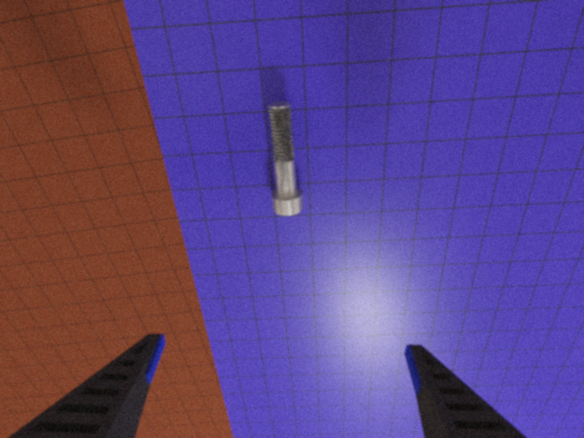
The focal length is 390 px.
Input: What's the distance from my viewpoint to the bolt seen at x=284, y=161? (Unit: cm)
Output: 14 centimeters
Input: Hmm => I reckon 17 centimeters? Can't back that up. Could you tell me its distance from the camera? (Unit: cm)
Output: 14 centimeters
